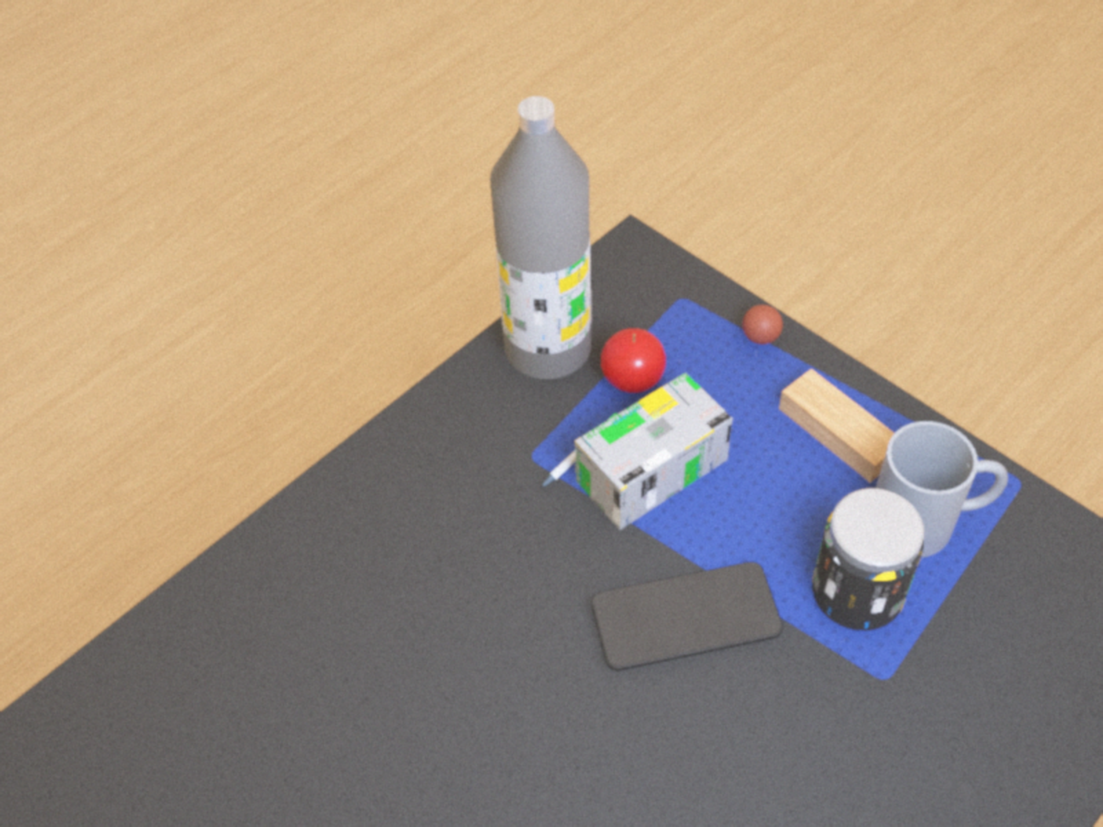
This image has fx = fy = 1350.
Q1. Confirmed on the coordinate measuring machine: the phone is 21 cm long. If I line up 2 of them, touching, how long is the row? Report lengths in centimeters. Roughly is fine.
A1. 42 cm

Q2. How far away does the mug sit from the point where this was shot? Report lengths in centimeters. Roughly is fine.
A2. 163 cm

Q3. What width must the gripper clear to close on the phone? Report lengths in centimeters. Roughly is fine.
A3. 10 cm

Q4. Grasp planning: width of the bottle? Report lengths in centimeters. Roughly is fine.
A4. 11 cm

